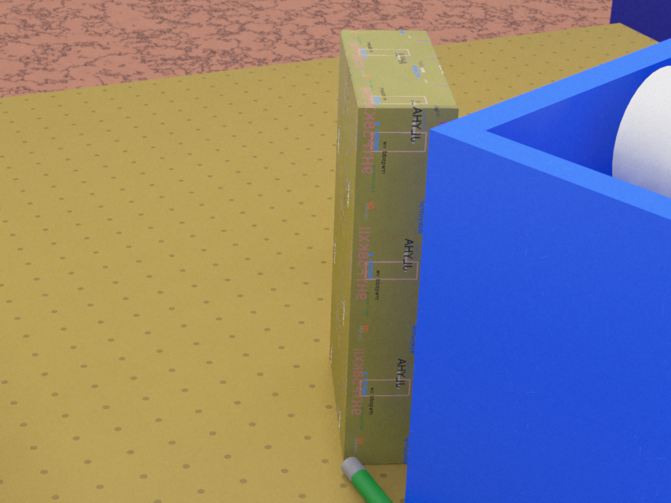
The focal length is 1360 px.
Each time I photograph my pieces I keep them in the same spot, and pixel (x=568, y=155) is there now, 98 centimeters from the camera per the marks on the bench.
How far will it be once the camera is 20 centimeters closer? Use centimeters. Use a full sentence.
Going by the figure you gave, it's 78 centimeters.

